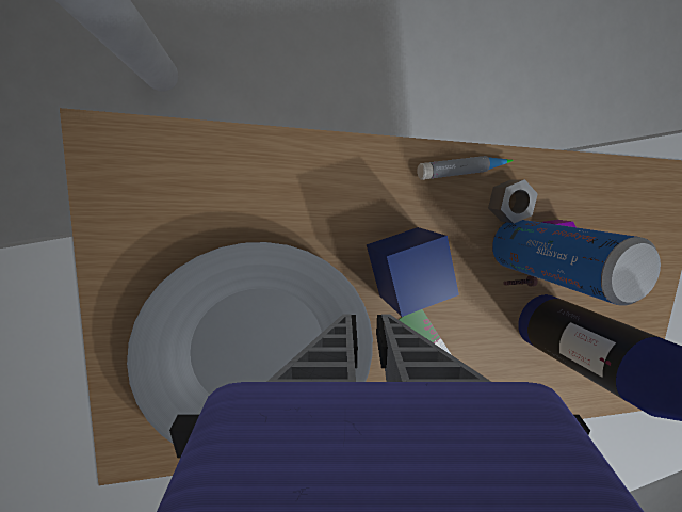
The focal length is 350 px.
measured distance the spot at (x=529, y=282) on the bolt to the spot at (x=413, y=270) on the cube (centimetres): 17.4
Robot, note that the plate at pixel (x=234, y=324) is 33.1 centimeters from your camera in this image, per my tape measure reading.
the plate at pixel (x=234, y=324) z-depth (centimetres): 33.1
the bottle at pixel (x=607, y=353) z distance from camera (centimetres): 31.1
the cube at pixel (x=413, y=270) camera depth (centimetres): 30.4
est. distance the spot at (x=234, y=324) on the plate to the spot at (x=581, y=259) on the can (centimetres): 29.8
